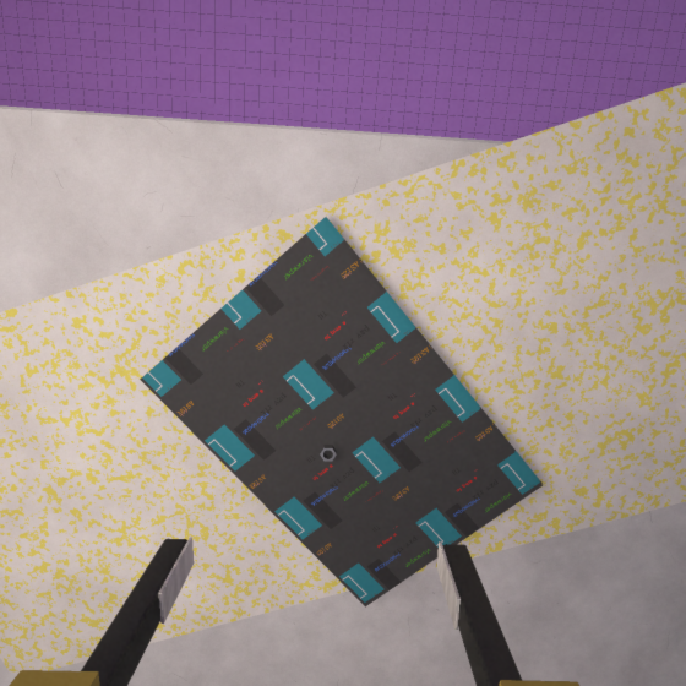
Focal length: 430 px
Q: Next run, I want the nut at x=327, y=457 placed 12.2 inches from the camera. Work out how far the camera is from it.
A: 11.5 inches.
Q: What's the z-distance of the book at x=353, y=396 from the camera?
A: 11.2 inches.
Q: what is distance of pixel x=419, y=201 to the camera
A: 10.4 inches.
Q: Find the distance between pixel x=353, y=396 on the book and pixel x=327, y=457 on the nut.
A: 1.8 inches.
